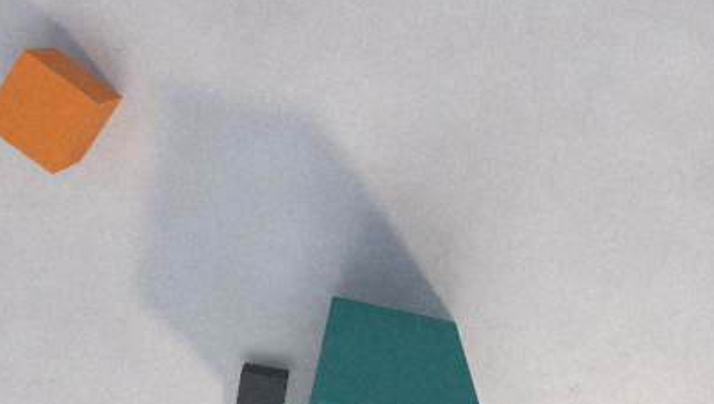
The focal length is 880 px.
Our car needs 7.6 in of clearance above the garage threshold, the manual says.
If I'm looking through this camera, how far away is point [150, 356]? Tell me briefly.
13.5 in, roughly.
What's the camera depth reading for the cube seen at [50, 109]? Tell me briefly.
11.6 in.
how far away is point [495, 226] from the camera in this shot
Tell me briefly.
13 in.
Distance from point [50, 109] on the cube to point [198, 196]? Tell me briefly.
My estimate is 2.5 in.
